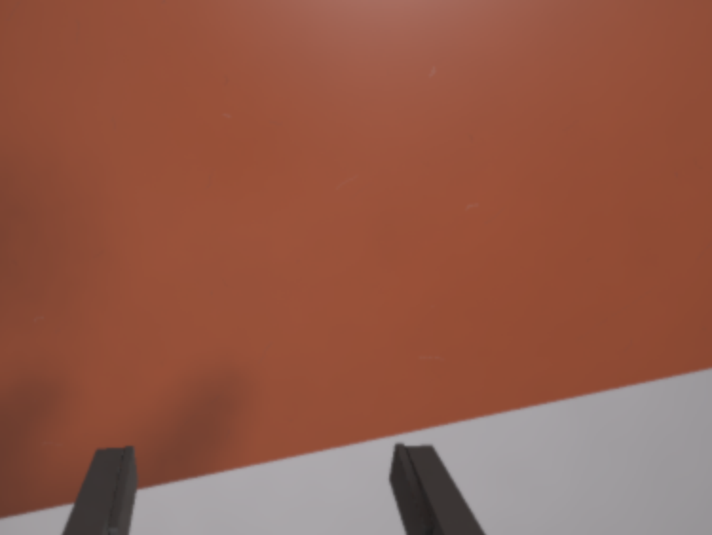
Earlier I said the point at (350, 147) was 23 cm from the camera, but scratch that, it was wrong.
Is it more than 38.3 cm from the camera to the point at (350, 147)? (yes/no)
No
